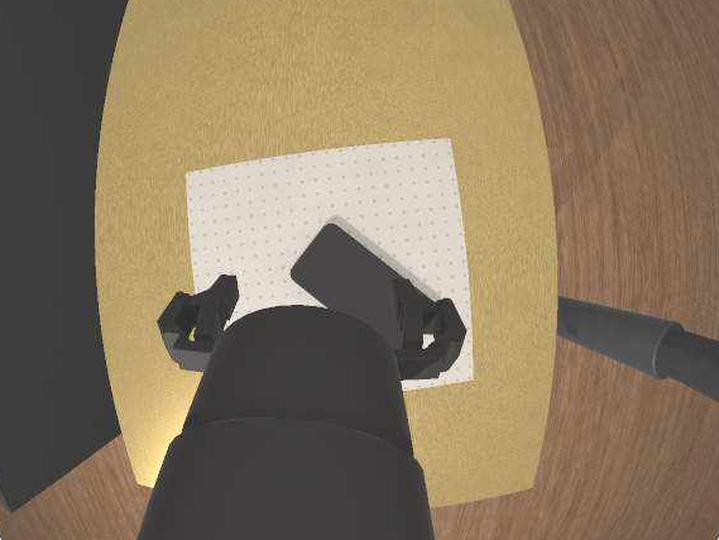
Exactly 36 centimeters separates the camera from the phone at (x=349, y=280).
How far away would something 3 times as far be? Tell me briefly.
That comes to 108 centimeters.

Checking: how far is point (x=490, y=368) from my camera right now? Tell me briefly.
Point (x=490, y=368) sits 37.6 centimeters from the camera.

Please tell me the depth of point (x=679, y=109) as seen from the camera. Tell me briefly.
The scene depth at point (x=679, y=109) is 128.2 centimeters.

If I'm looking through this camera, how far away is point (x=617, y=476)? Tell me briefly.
Point (x=617, y=476) sits 140.6 centimeters from the camera.

